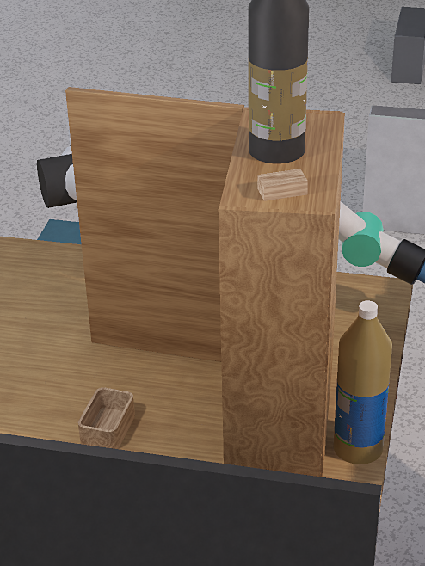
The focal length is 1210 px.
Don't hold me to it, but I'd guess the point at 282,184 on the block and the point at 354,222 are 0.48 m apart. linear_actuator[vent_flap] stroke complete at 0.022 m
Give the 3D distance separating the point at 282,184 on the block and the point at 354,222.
0.57 m.

